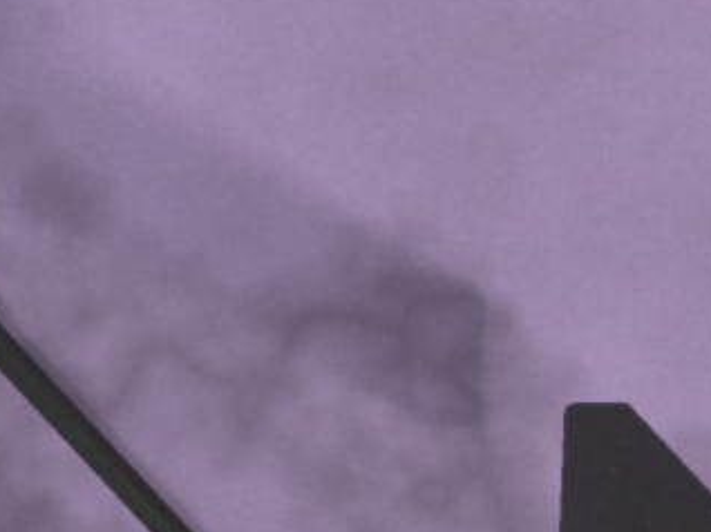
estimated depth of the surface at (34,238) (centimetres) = 12.4
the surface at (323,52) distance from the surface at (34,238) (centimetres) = 4.7
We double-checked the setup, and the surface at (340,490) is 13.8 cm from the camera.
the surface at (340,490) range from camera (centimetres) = 13.8
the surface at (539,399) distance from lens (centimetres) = 13.8
